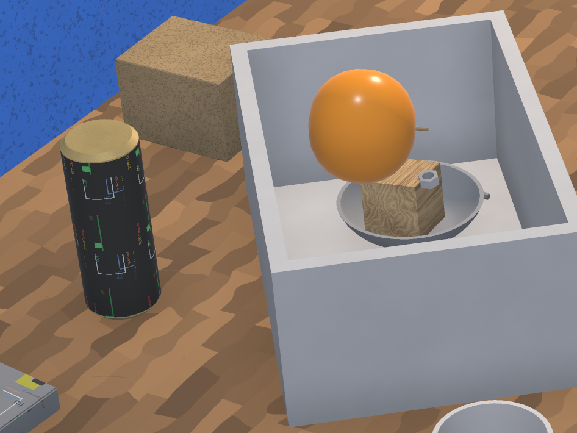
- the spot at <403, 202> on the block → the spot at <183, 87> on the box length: 0.23 m
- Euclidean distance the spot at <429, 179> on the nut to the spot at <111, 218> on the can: 0.22 m
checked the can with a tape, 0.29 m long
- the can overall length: 0.29 m
